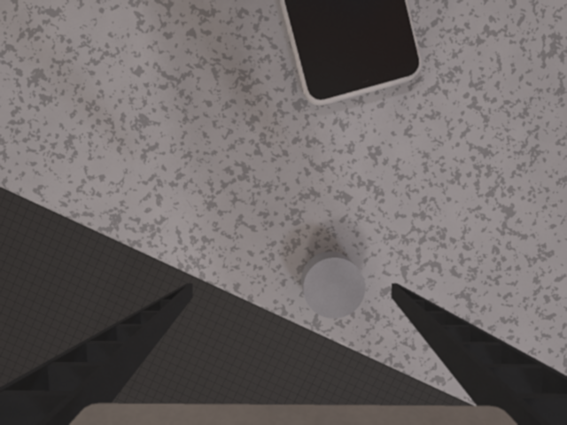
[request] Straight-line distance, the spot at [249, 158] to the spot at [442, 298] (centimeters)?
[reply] 16 centimeters
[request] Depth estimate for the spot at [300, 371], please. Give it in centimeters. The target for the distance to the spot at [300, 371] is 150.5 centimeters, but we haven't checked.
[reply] 100.7 centimeters
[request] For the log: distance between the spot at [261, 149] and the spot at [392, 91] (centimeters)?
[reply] 9.2 centimeters
